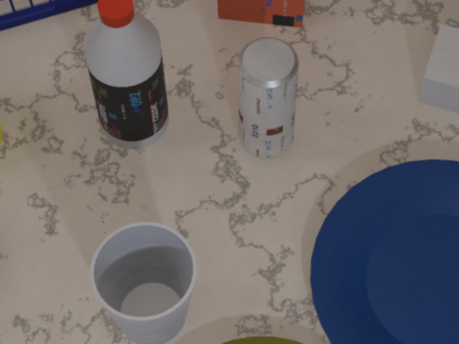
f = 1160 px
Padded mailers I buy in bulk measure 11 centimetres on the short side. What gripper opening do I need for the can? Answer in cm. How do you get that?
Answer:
Distance ~ 103.3 cm
Endpoints: (239, 97), (295, 97)
Apparent span = 295 - 239 = 56 px
Real span = distance * apparent span / focal length = 103.3 * 56 / 1160 = 5.0 cm
